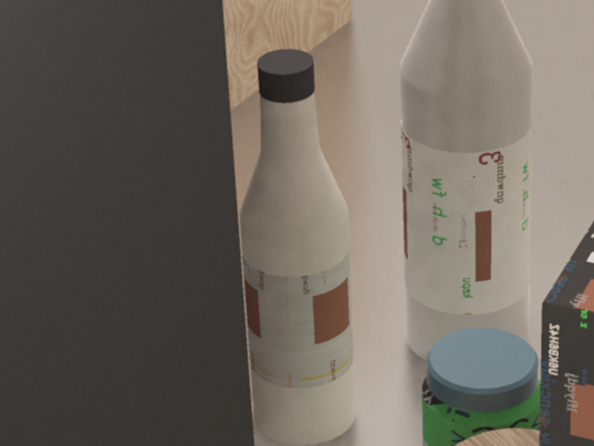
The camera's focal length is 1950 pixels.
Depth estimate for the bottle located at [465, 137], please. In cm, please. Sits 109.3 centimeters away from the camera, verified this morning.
109.3
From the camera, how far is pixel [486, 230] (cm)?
112.6
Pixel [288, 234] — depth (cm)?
104.9
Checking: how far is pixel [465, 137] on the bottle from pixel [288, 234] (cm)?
12.1
